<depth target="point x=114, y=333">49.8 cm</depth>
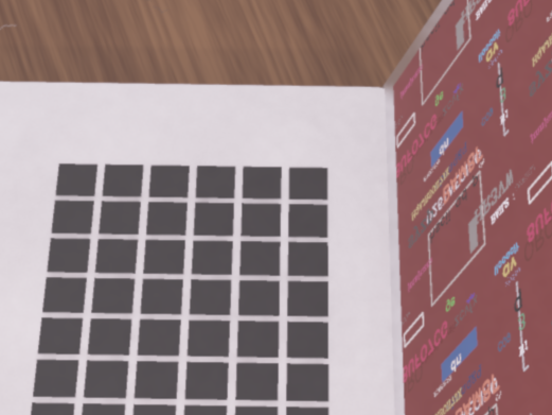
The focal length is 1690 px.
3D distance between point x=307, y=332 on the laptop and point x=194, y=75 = 11.6 cm.
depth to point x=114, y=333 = 49.8 cm.
